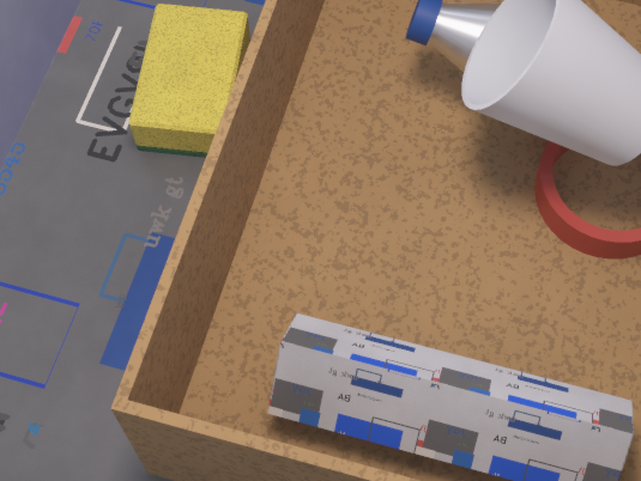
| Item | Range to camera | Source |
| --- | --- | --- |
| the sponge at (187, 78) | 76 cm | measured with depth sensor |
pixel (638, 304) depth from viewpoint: 72.3 cm
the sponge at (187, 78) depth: 76 cm
